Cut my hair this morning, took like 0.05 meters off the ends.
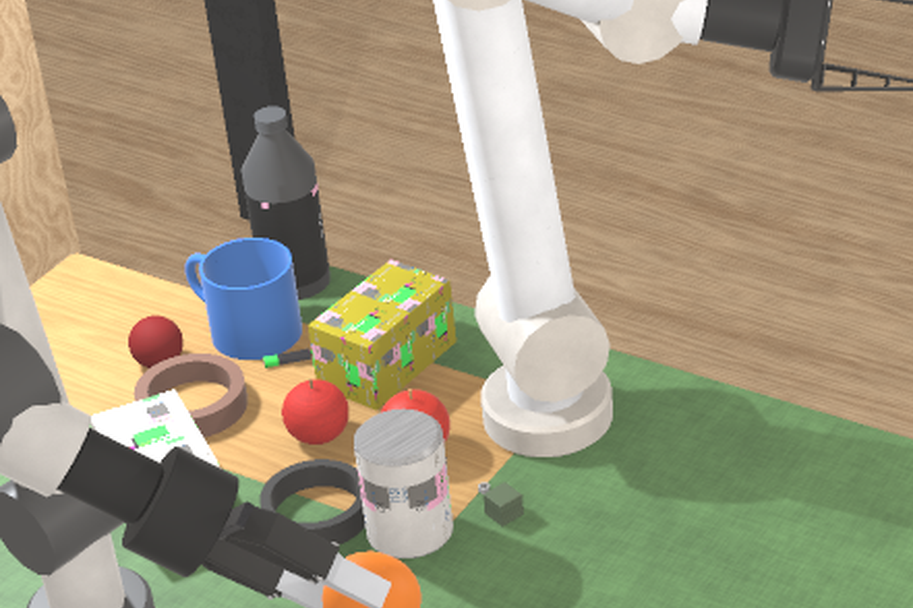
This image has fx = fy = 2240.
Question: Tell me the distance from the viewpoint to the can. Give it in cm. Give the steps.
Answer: Real size ≈ 12.6 cm
Edges: (395, 409), (411, 557)
Size in pixels = √((411 - 395)² + (557 - 409)²) = 149 px
Distance = focal length · real size / size in pixels = 2240 · 12.6 / 149 = 189.4 cm
